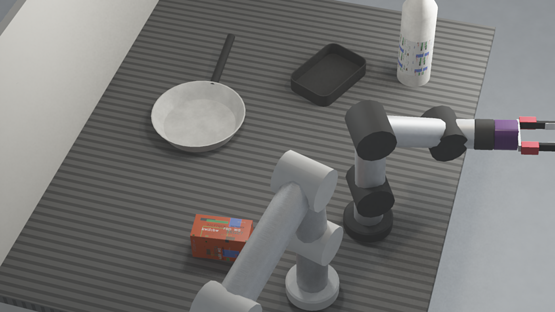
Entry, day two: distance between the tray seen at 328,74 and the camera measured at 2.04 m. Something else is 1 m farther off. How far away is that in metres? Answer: 3.04 m
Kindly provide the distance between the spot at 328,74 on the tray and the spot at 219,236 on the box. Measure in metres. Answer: 0.49 m
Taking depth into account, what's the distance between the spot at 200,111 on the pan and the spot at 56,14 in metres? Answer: 0.35 m
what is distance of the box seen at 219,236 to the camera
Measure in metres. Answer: 1.7 m
